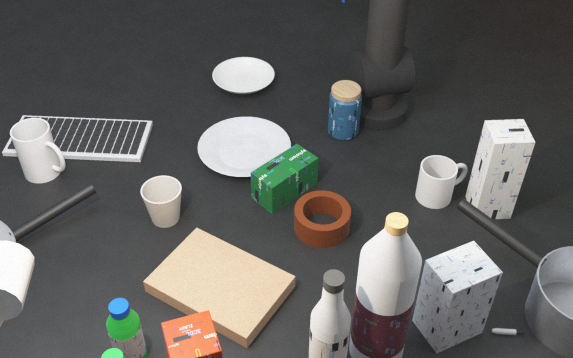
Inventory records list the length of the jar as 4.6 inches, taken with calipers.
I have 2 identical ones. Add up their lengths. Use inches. 9.2 inches
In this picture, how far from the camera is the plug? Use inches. 40.6 inches
